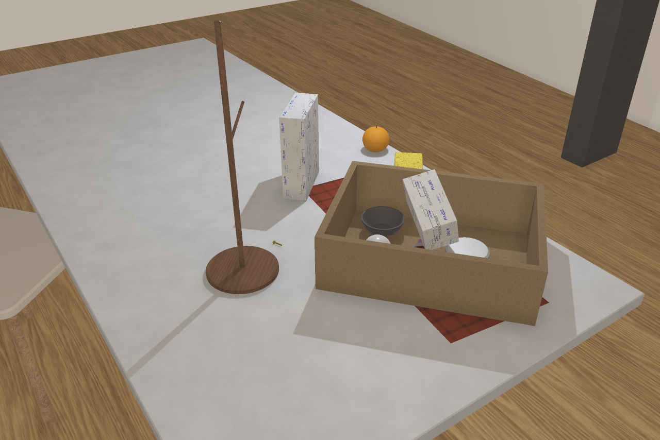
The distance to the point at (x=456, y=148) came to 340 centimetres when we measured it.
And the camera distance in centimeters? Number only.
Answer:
340
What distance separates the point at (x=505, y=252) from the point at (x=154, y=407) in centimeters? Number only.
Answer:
74.1
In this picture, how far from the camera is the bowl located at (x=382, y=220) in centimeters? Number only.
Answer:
135.5
